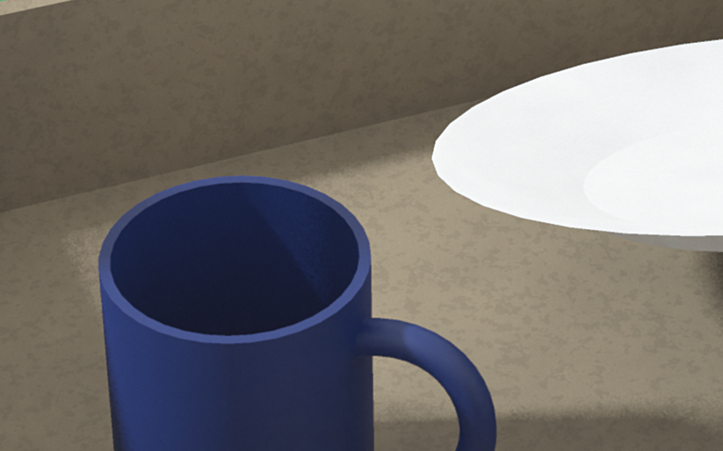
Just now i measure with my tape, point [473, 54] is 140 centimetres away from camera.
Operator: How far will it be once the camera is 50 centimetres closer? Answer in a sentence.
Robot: It works out to 90 centimetres.
